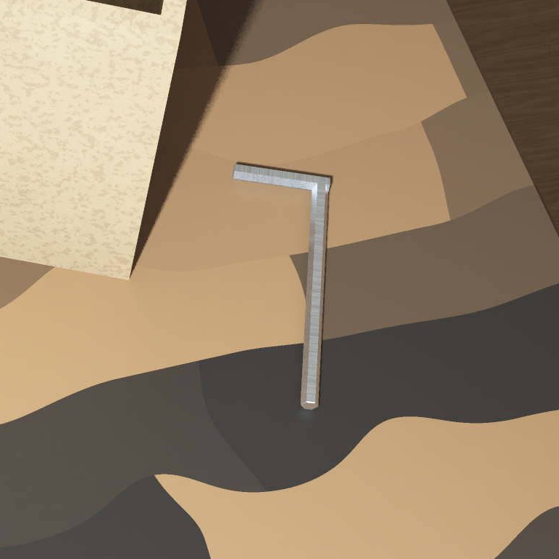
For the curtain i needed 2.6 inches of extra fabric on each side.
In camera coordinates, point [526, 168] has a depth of 24.6 inches.
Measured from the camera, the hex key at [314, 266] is 22.9 inches away.
